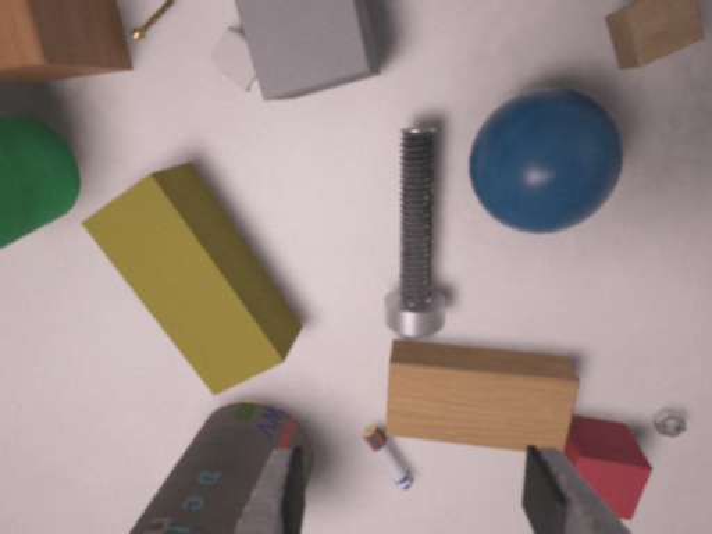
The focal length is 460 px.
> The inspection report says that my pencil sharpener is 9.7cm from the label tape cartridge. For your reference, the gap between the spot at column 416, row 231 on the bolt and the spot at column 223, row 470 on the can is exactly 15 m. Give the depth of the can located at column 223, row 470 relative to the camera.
22.8cm
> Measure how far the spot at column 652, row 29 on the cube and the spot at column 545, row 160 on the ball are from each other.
6.8cm
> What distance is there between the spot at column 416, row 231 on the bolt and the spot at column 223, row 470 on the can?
Roughly 15cm. The 15 m figure must have the wrong number or unit.
